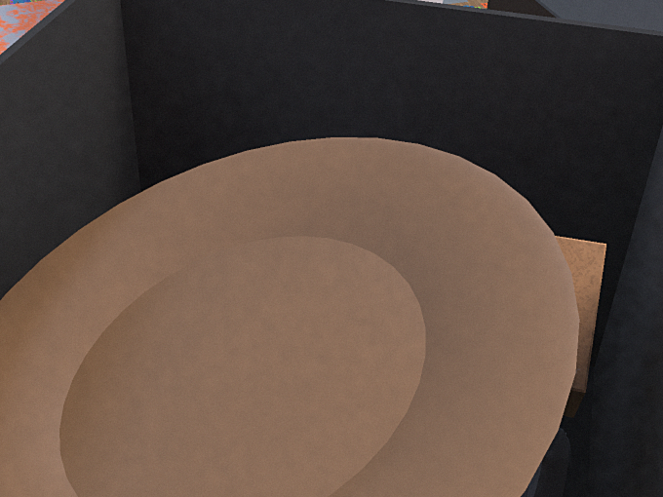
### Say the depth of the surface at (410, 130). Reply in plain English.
Close to 511 millimeters.

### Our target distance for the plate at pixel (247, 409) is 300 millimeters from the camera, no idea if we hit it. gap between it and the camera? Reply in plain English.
It's about 320 millimeters away.

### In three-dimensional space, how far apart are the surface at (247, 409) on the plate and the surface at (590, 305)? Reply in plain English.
About 133 millimeters, straight-line.

